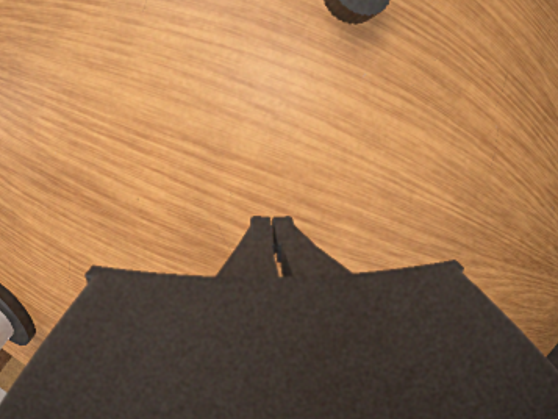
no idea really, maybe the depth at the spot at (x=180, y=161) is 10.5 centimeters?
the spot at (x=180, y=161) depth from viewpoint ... 15.6 centimeters.
